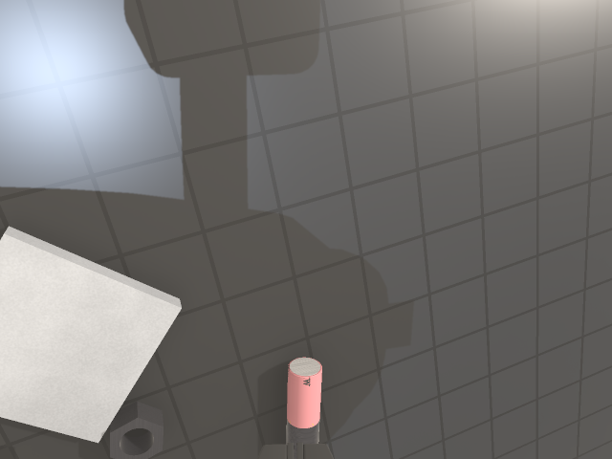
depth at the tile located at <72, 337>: 6.9 in
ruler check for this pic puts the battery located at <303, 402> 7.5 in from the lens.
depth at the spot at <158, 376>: 7.1 in
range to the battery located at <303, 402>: 7.5 in
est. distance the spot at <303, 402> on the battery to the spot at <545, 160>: 5.4 in
